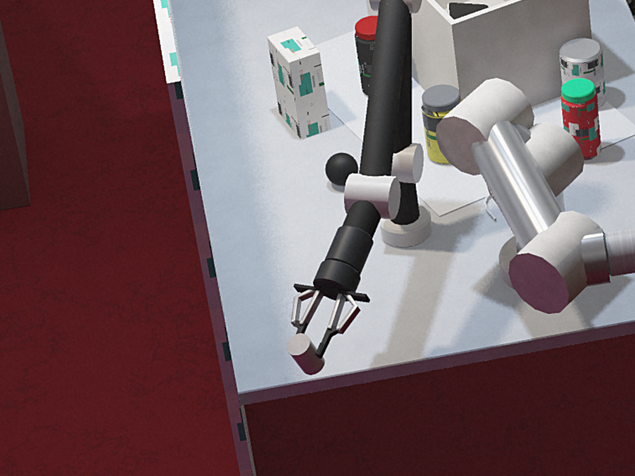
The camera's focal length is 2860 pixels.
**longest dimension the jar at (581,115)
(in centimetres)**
Approximately 14 centimetres.

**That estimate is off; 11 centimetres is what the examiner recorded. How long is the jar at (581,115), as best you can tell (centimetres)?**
11 centimetres.

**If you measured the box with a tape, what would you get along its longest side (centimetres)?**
Approximately 15 centimetres.

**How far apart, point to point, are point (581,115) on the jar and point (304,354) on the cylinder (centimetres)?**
Approximately 62 centimetres.

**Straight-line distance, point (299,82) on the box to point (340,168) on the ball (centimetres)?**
Approximately 15 centimetres.

